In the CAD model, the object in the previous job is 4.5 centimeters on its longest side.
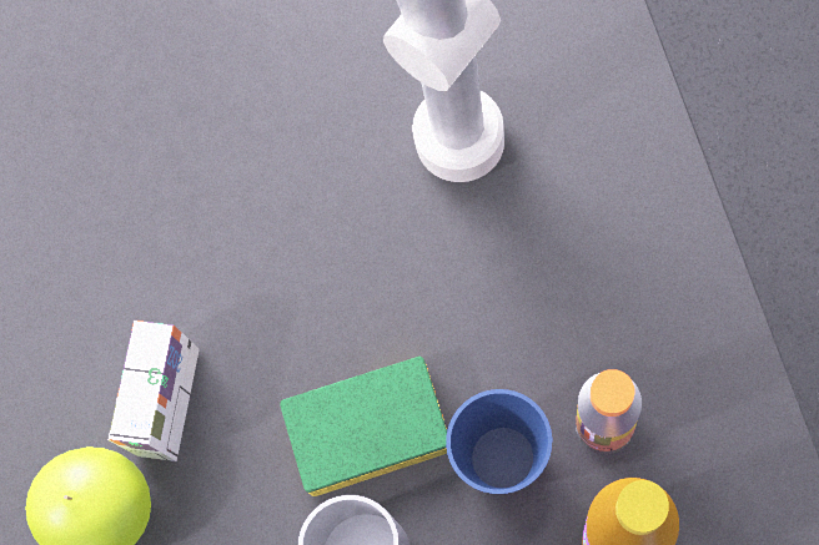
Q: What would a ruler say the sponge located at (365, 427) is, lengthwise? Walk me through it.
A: Depth ≈ 98.5 cm
Endpoints: (294, 449), (438, 403)
Span in pixels = √((438 − 294)² + (449 − 403)²) = 151 px
Focal length ≈ 1330 px
Actual span = depth × span in pixels / focal length = 98.5 × 151 / 1330 = 11.2 cm
